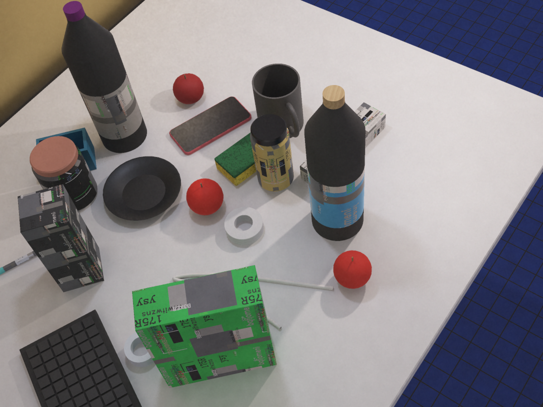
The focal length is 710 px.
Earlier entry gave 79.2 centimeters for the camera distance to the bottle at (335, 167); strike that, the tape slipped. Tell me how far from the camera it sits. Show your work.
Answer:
Actual size ≈ 8.4 cm
Edge pixels: (307, 163), (364, 163)
Size in the image = 364 - 307 = 57 px
Distance from the camera = focal length * actual size / size in the image = 710 * 8.4 / 57 = 104.6 cm
